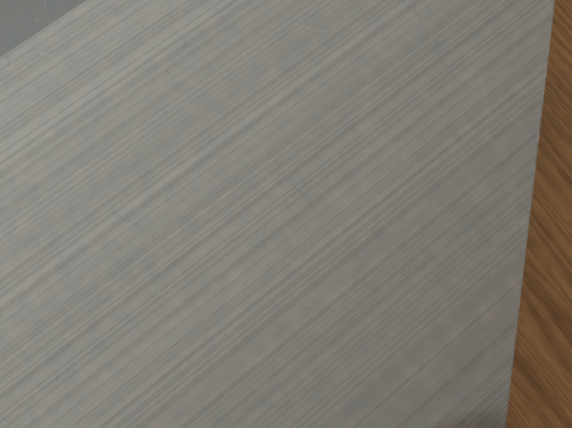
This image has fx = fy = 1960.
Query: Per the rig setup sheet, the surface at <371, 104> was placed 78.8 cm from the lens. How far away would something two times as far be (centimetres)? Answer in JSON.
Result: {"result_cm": 157.6}
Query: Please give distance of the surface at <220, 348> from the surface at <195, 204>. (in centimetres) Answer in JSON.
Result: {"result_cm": 9.2}
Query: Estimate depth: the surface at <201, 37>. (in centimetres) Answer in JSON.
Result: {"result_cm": 67.4}
